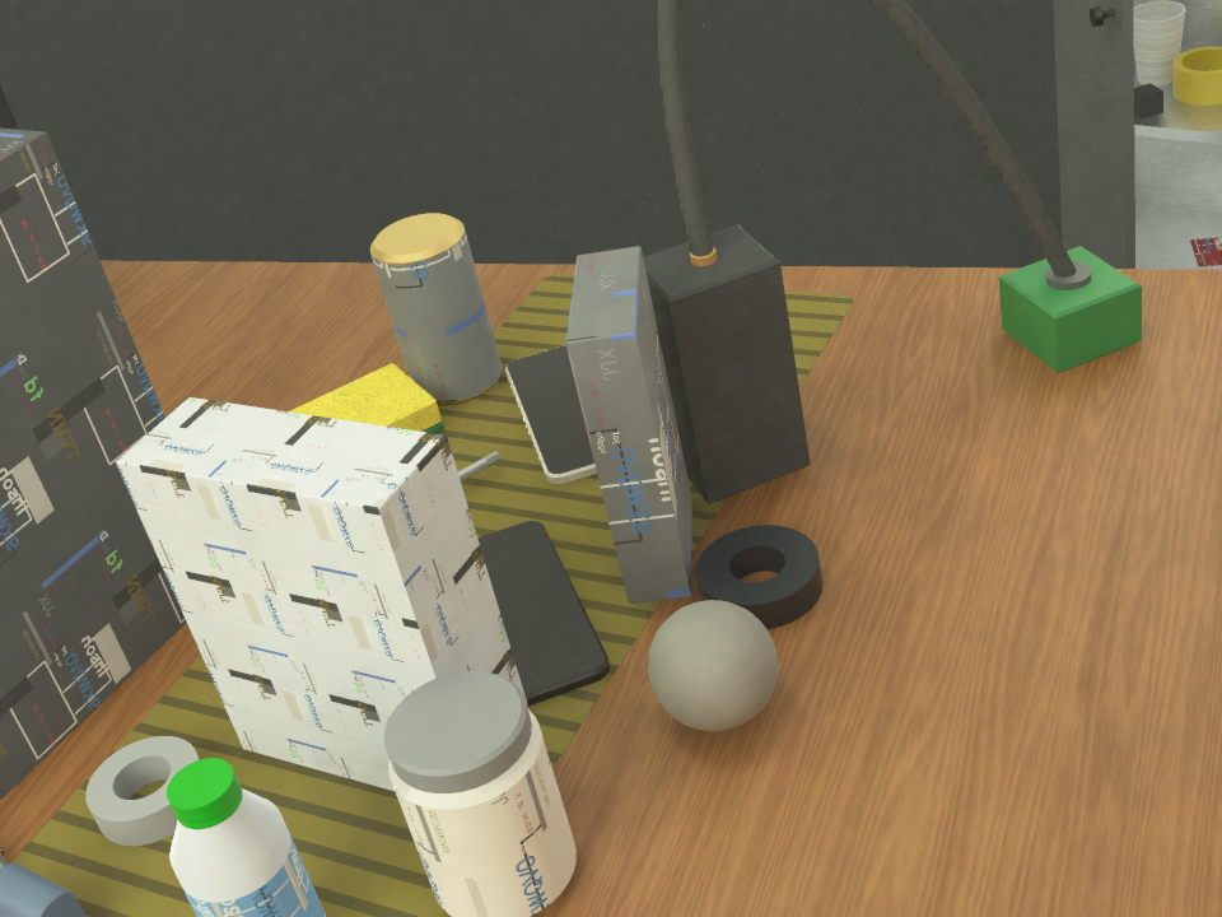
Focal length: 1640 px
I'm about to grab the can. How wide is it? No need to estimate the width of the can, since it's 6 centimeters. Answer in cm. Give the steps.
Actual size: about 6.0 cm (given)
So the width is 6.0 cm.
